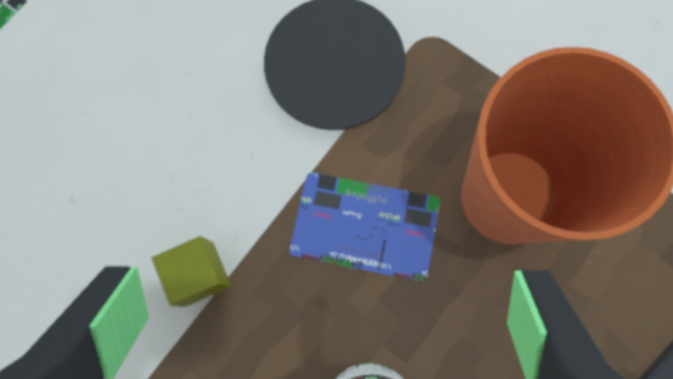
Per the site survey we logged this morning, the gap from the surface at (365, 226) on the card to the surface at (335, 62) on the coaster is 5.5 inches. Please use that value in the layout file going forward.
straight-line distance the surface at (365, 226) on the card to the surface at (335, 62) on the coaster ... 5.5 inches
